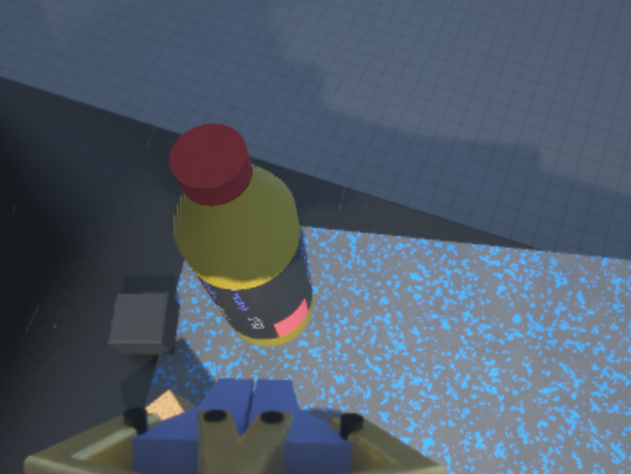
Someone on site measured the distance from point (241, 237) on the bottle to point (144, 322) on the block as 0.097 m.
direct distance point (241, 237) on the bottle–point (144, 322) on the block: 0.097 m
